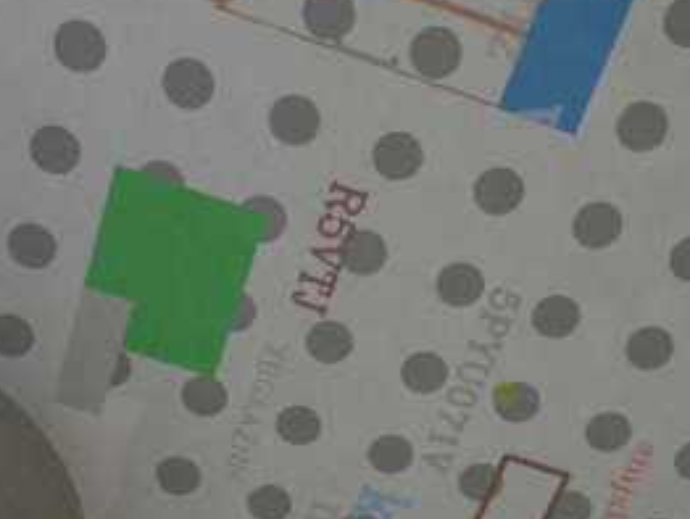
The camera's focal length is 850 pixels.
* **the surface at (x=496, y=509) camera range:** 0.201 meters
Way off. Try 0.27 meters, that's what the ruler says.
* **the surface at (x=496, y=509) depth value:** 0.27 meters
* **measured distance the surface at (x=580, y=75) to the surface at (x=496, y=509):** 0.138 meters
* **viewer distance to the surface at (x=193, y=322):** 0.252 meters
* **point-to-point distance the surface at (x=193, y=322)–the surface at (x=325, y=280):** 0.041 meters
